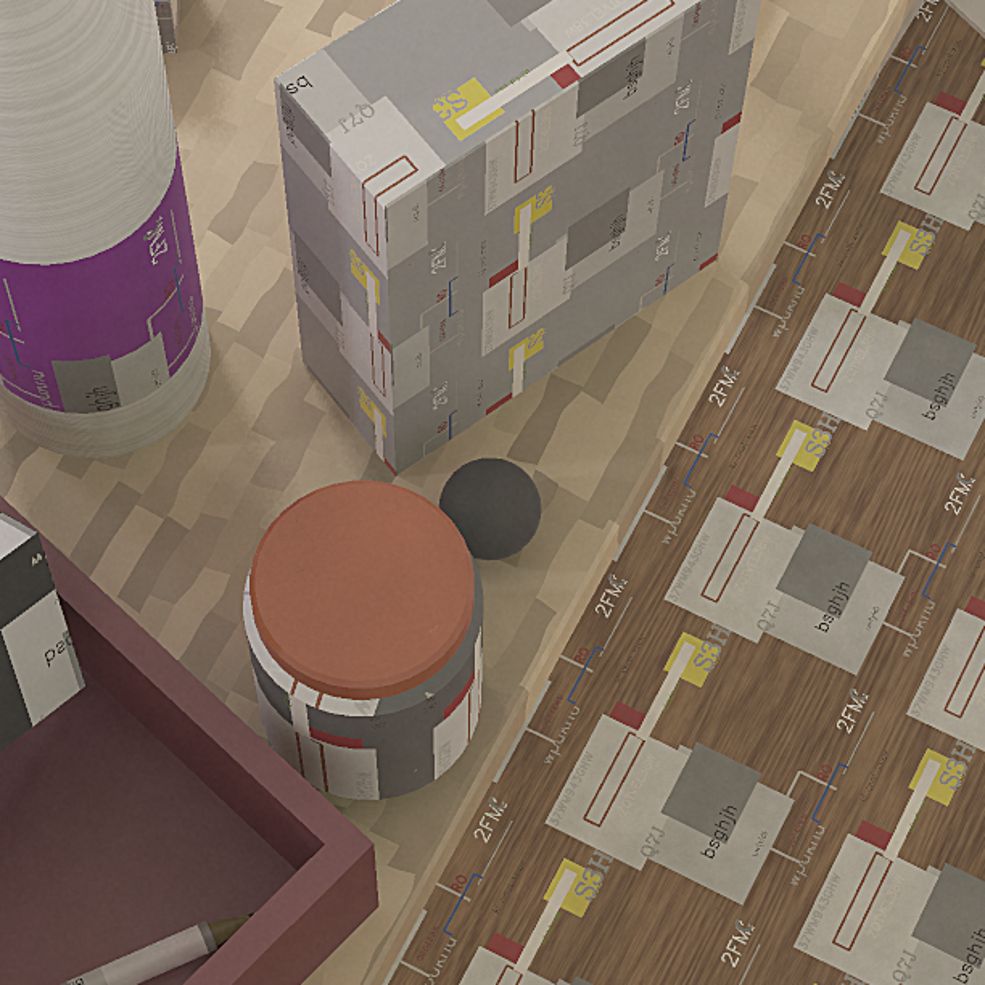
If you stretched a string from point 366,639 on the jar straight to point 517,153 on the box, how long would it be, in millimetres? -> 168 millimetres
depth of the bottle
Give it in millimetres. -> 926 millimetres
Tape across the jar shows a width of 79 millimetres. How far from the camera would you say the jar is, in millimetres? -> 968 millimetres
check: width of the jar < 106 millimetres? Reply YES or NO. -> YES
